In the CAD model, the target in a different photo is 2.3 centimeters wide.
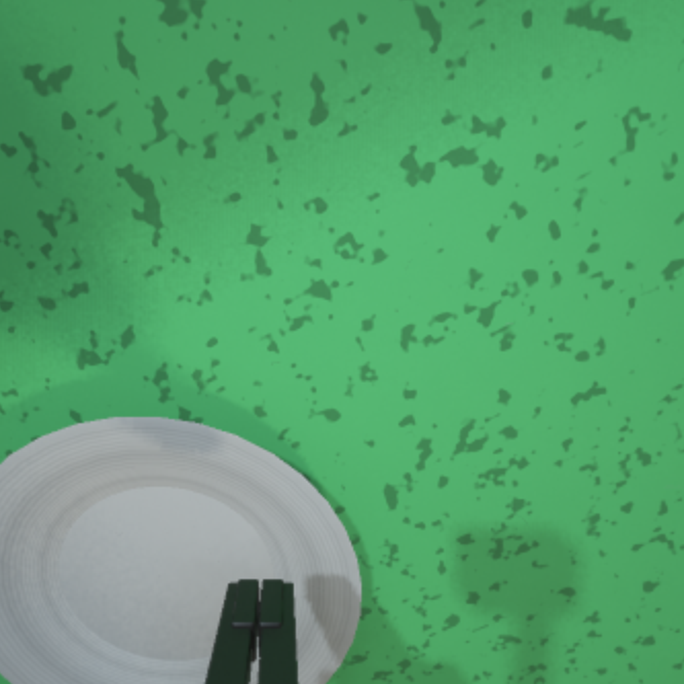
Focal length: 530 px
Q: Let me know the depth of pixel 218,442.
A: About 17.5 centimeters.
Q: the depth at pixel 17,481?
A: About 17.4 centimeters.
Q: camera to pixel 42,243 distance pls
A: About 17 centimeters.
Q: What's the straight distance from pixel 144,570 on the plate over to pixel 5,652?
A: About 6.5 centimeters.
